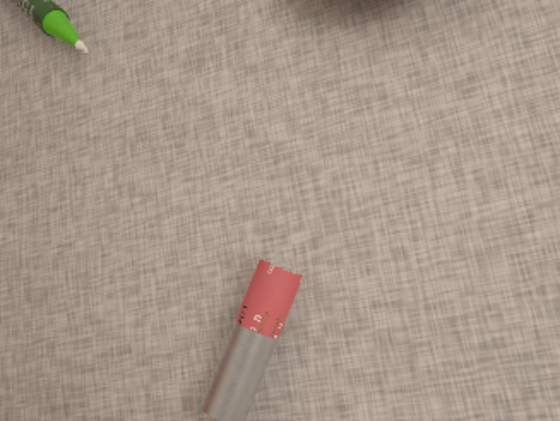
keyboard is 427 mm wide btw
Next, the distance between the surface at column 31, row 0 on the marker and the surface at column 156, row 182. approx. 135 mm
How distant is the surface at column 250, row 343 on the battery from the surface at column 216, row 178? approx. 87 mm
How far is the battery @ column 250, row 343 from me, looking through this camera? approx. 233 mm
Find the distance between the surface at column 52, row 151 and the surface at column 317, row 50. approx. 161 mm
